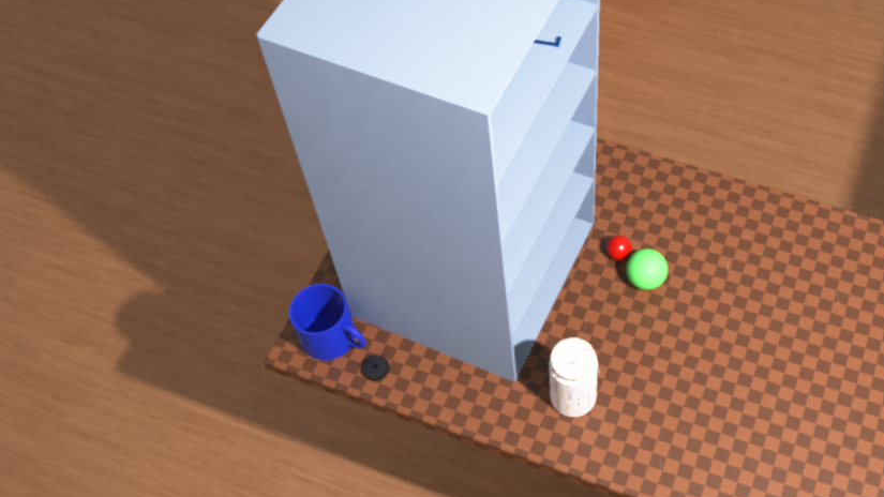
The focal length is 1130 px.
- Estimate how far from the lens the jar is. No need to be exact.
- Its depth is about 1.6 m.
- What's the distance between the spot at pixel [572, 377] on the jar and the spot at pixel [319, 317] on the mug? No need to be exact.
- Approximately 0.5 m.
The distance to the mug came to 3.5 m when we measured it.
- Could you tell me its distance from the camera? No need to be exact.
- 3.5 m, going by the figure you gave.
